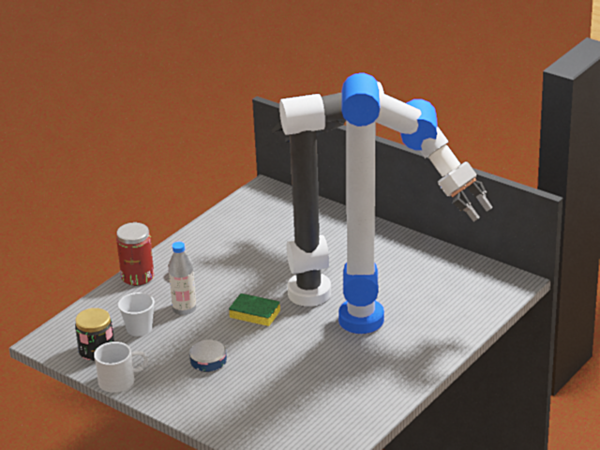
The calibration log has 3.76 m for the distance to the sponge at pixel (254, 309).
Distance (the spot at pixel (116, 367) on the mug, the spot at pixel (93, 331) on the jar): 0.13 m
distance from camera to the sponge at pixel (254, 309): 3.76 m
